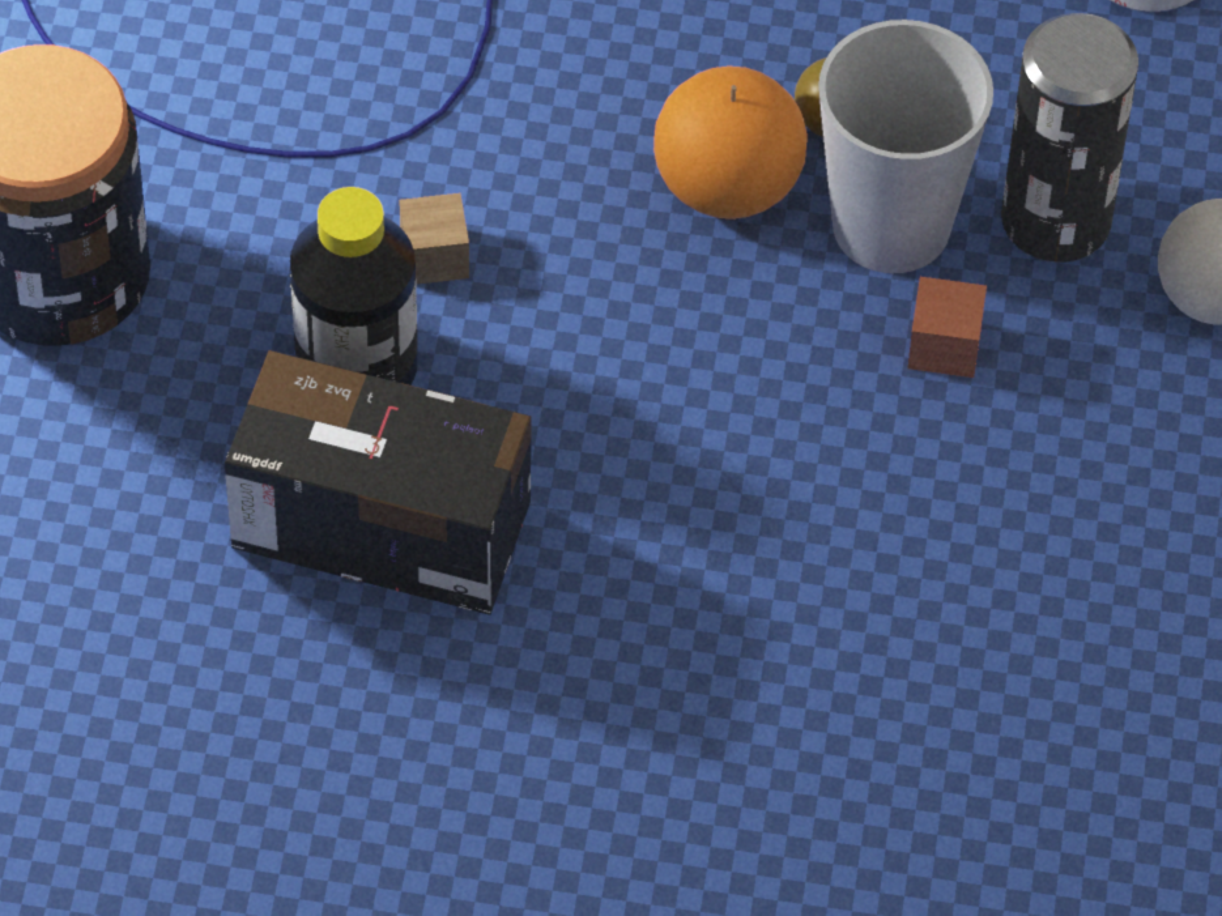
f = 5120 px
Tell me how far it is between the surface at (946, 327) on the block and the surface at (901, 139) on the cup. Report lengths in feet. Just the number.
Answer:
0.4
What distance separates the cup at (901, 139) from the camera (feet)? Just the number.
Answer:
8.1
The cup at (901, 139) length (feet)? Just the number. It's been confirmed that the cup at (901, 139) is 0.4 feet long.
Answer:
0.4
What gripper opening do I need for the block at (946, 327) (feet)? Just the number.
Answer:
0.1
